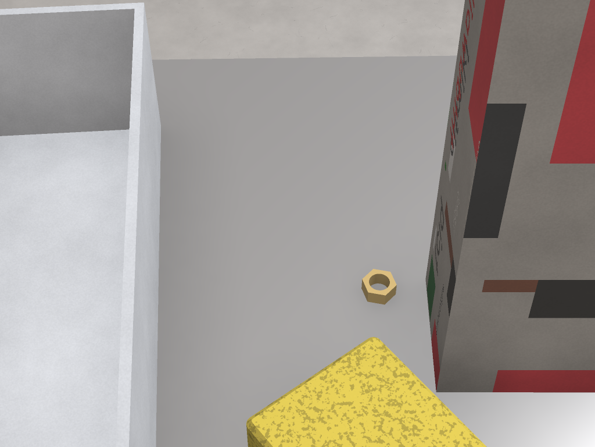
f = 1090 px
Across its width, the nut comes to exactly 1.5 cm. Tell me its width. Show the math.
True size ≈ 1.5 cm (given)
There's nothing to calculate: the width is 1.5 cm.
